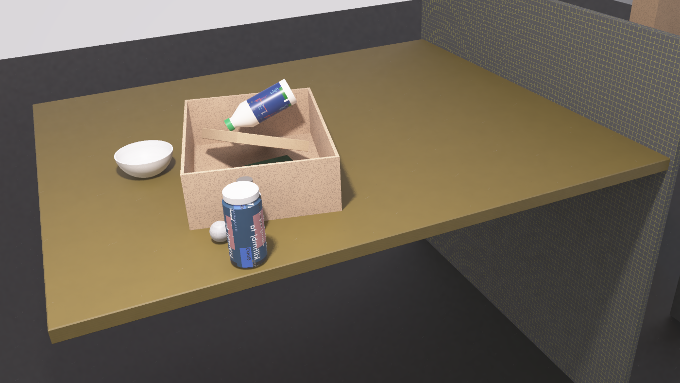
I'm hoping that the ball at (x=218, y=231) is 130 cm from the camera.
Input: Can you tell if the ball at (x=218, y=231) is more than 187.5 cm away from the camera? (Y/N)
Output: N
